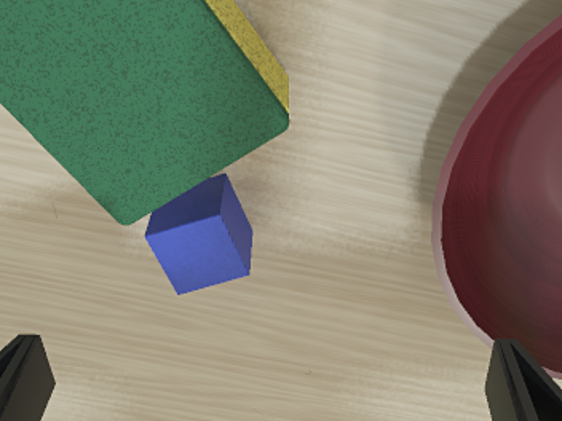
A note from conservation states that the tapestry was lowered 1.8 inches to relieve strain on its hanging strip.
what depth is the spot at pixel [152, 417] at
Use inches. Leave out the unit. 11.9
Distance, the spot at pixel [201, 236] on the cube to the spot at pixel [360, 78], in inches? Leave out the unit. 2.8
